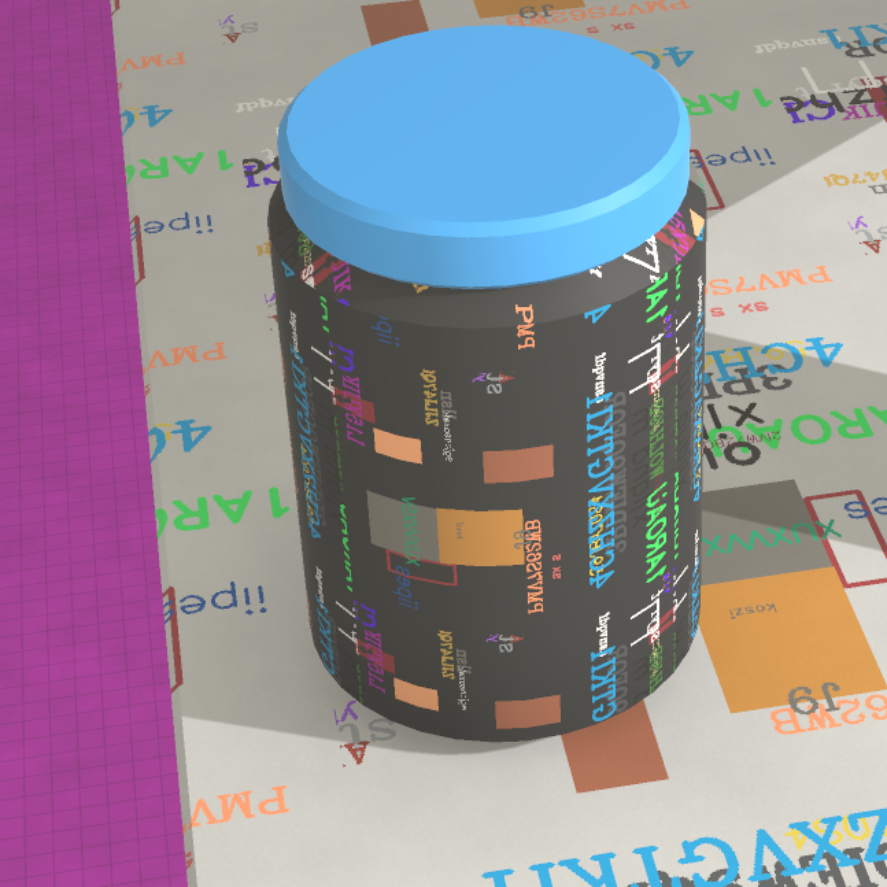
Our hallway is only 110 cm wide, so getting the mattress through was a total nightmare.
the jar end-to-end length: 15.1 cm
